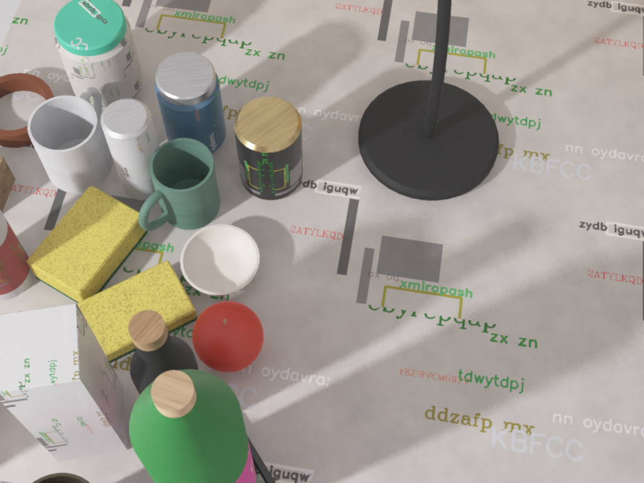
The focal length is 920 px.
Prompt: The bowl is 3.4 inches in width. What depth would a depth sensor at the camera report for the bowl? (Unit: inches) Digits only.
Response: 40.6

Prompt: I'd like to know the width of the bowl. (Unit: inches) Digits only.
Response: 3.4

